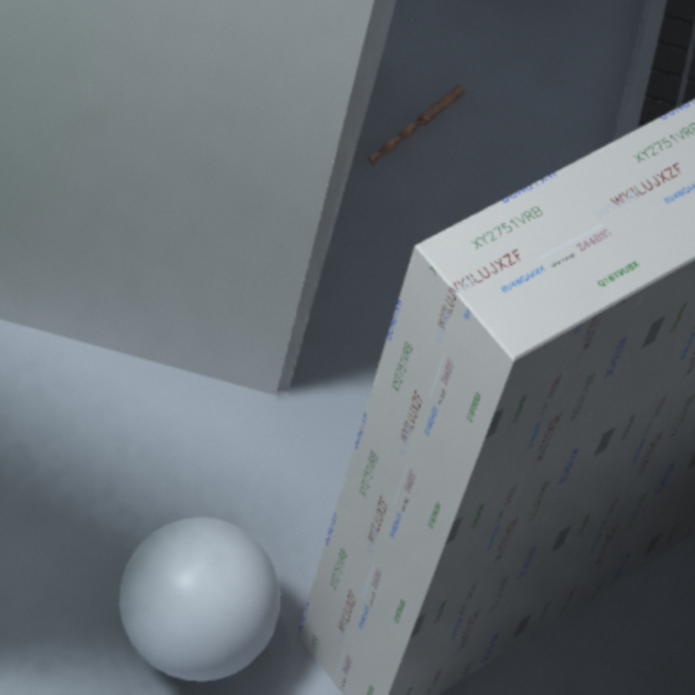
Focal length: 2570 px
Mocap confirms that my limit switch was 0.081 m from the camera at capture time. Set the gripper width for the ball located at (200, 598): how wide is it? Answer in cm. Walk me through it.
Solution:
Distance from the camera ≈ 104.7 cm
Opposite edges: (141, 656), (255, 542)
Size in the image = √((255 − 141)² + (656 − 542)²) = 161 px
True size = distance from the camera × size in the image / focal length = 104.7 × 161 / 2570 = 6.6 cm
